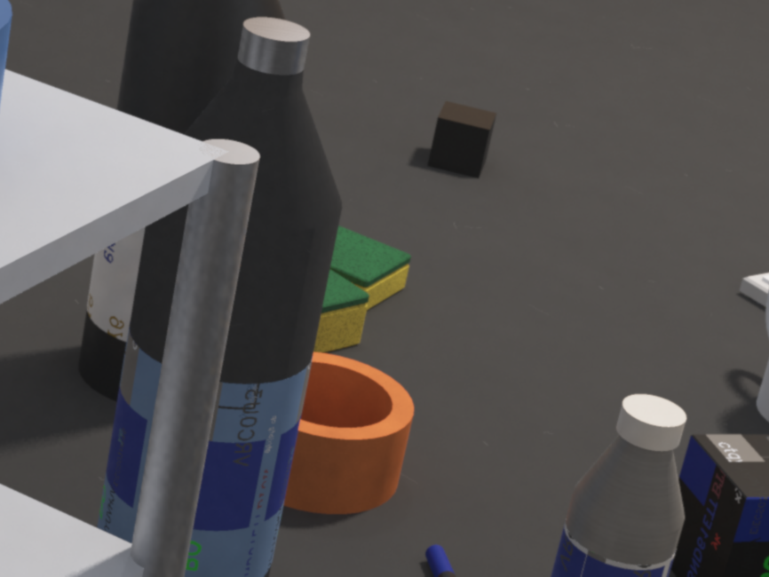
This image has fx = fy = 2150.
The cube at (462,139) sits 168.8cm from the camera.
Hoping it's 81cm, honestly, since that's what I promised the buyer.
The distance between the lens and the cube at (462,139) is 168.8cm.
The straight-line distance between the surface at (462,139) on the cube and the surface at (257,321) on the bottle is 74.2cm.
